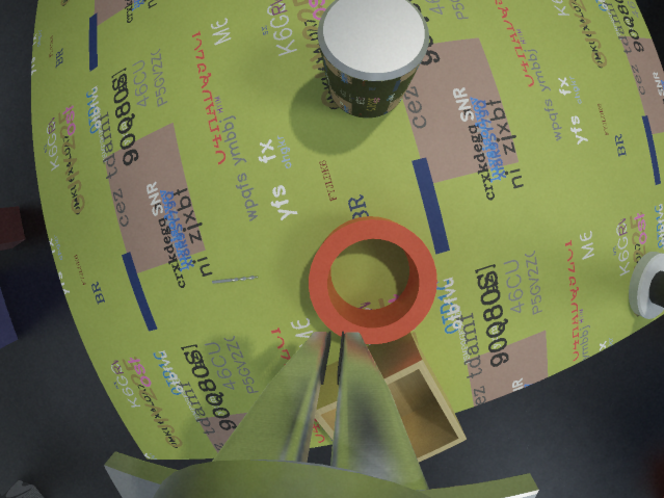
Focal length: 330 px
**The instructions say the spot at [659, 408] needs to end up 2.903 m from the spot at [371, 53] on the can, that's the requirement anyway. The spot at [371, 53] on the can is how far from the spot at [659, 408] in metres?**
approx. 2.136 m

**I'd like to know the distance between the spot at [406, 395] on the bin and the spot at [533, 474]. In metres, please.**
approx. 1.417 m

